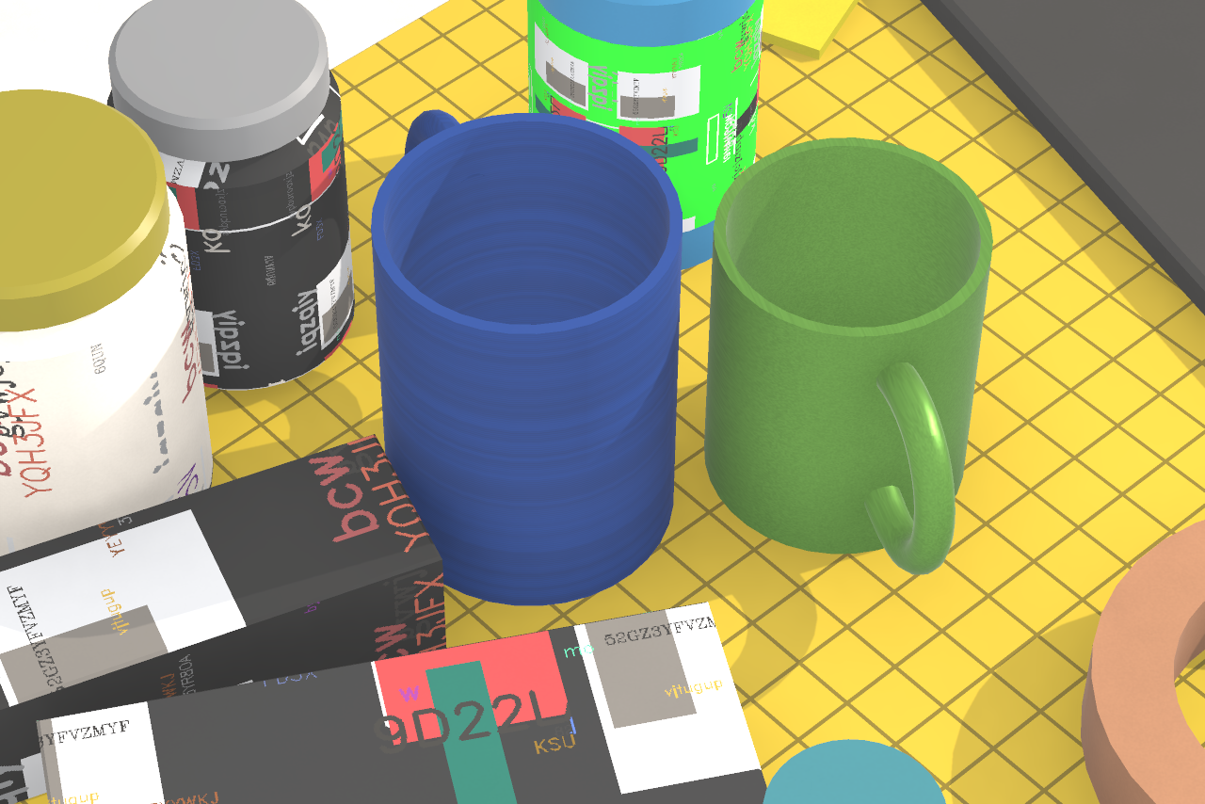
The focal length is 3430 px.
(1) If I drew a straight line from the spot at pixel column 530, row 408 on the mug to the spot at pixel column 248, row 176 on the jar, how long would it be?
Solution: Around 10.1 cm, point to point.
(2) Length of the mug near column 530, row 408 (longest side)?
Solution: About 12.6 cm.
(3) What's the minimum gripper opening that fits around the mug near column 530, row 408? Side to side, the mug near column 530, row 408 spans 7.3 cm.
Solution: Using the given value, 7.3 cm.
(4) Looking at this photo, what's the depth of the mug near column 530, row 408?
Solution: The camera is 81.6 cm from the mug near column 530, row 408.
